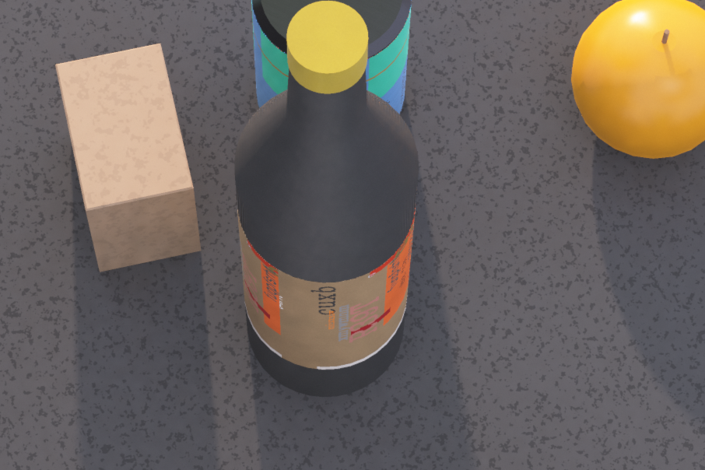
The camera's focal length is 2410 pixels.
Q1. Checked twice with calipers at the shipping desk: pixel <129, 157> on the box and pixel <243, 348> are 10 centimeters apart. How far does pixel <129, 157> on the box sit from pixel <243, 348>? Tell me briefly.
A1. You said it's 10 centimeters.

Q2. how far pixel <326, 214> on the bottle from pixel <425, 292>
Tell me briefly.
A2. I get 18.9 centimeters.

